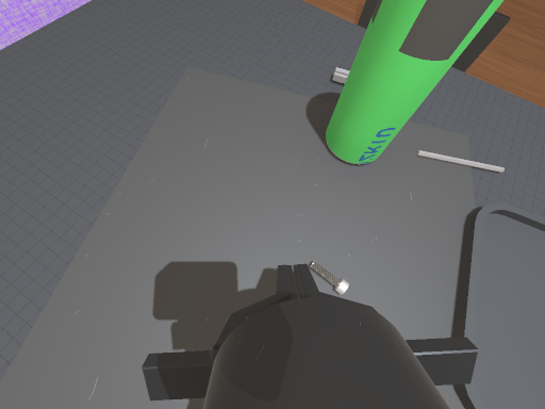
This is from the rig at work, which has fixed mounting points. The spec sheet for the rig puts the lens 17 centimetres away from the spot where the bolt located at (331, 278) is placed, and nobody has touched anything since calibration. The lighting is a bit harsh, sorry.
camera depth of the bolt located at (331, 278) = 17 centimetres.
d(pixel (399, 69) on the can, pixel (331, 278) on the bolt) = 13.2 centimetres.
